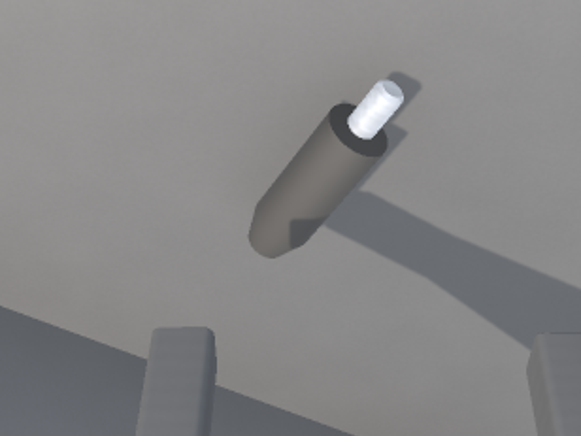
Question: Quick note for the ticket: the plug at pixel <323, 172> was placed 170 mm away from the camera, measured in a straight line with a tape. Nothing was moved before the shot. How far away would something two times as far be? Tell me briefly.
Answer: That comes to 340 mm.

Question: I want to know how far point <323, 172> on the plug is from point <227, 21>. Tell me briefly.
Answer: A string stretched from point <323, 172> on the plug to point <227, 21> would measure 31 mm.

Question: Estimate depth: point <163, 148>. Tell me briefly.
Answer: The camera is separated from point <163, 148> by 183 mm.

